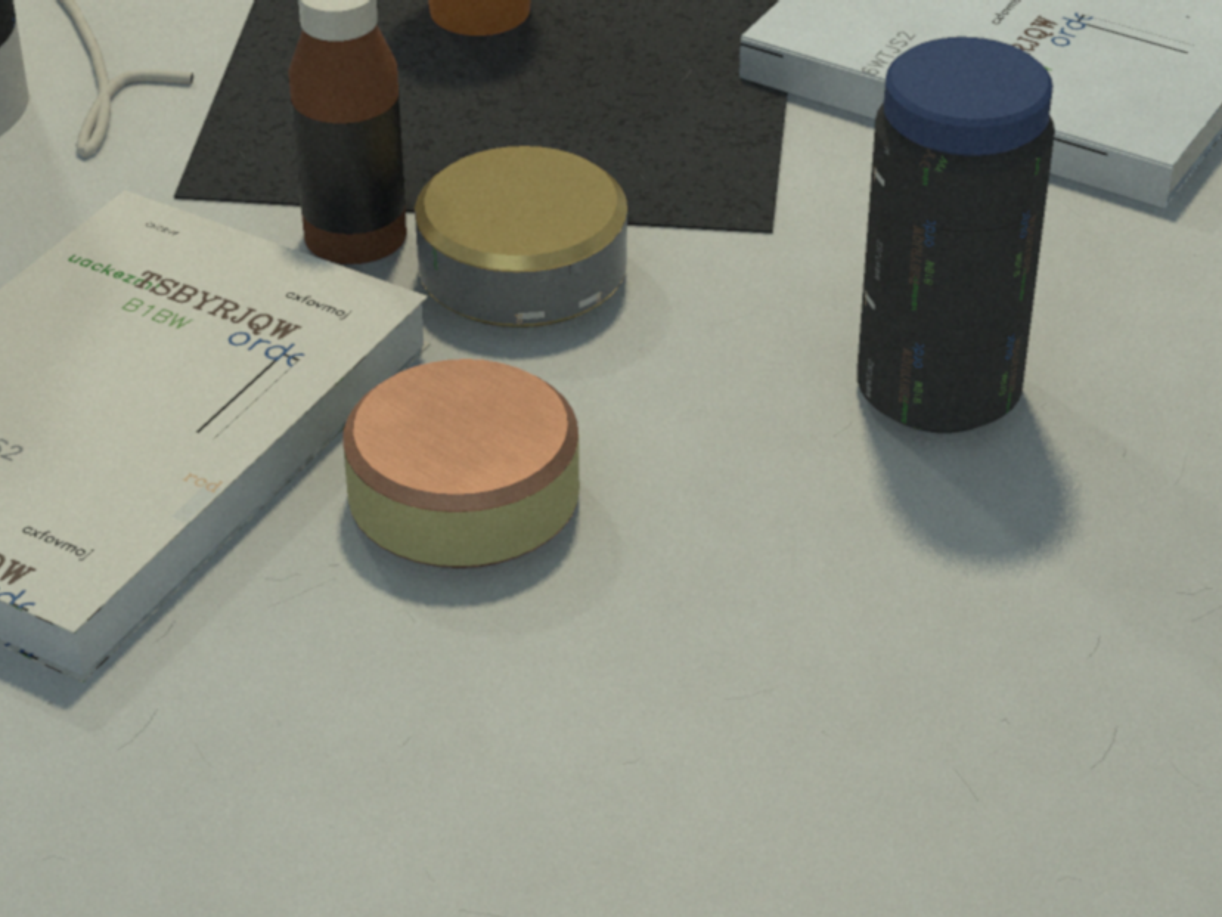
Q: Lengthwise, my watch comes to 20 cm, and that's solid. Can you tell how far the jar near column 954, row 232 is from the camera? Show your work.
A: Real size ≈ 14.7 cm
Opposite edges: (927, 430), (976, 37)
Apparent size = √((976 - 927)² + (430 - 37)²) = 396 px
Focal length ≈ 2670 px
Depth = focal length · real size / apparent size = 2670 · 14.7 / 396 = 99.1 cm
